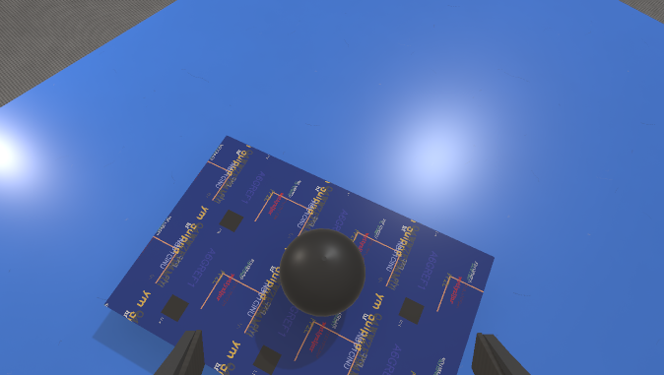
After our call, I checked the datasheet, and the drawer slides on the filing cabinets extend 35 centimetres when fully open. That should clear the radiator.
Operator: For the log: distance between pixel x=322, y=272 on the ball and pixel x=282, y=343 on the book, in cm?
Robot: 7 centimetres.
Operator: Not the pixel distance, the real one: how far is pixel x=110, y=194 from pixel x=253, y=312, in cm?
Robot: 16.8 centimetres.
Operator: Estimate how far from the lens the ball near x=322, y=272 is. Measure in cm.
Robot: 25.8 centimetres.
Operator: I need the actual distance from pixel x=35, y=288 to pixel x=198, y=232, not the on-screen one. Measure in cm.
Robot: 13.2 centimetres.
